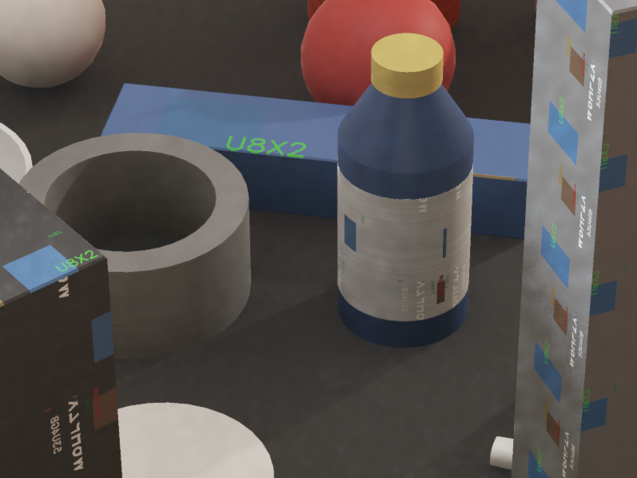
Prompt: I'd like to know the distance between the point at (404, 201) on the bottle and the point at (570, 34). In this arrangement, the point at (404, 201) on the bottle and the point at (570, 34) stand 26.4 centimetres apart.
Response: 26.4 centimetres

